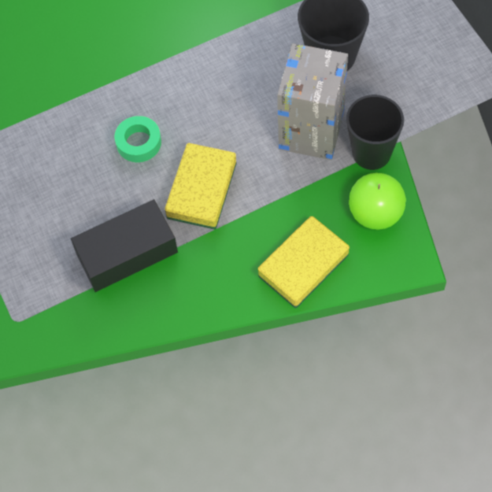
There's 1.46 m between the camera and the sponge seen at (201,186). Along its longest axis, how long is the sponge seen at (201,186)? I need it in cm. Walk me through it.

Depth ≈ 146.0 cm (as stated)
Edge pixels: (188, 224), (212, 148)
Span in pixels = √((212 − 188)² + (224 − 148)²) = 80 px
Focal length ≈ 1210 px
Physical span = depth × span in pixels ÷ focal length = 146.0 × 80 ÷ 1210 = 9.7 cm
